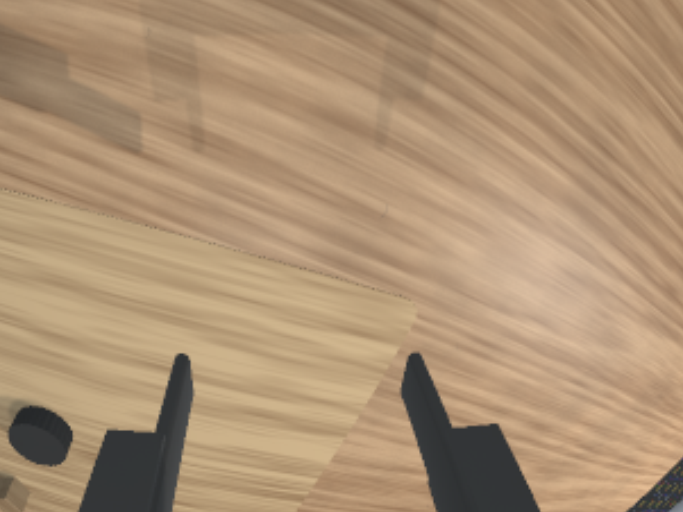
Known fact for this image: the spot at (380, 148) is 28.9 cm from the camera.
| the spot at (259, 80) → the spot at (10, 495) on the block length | 48.8 cm |
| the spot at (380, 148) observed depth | 28.9 cm |
